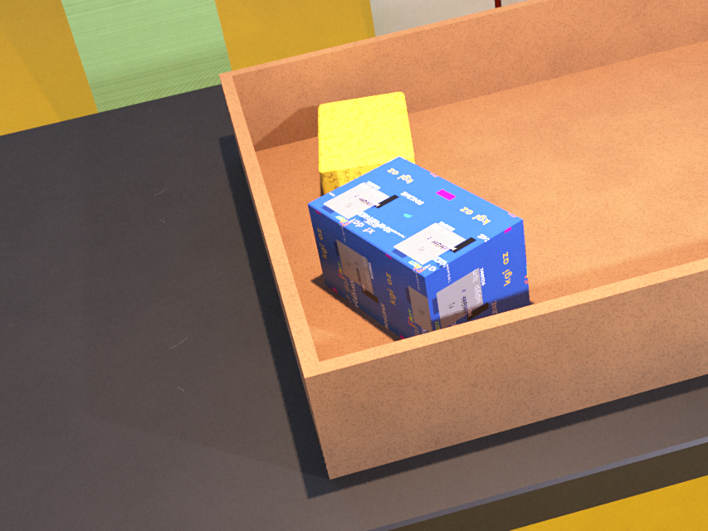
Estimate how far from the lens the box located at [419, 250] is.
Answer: 25 inches
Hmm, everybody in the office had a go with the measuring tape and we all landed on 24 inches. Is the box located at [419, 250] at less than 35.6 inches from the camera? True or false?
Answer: true
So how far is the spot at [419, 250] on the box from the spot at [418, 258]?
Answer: 0.3 inches
